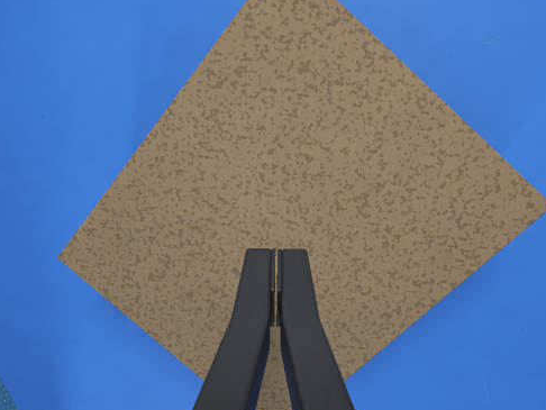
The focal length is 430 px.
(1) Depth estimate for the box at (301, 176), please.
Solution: About 18.4 cm.
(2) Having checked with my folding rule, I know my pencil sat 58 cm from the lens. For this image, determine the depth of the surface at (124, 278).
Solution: About 20.6 cm.
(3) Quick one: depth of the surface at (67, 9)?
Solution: About 26.2 cm.
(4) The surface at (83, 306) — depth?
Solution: About 30.7 cm.
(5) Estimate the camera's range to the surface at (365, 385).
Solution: About 29.1 cm.
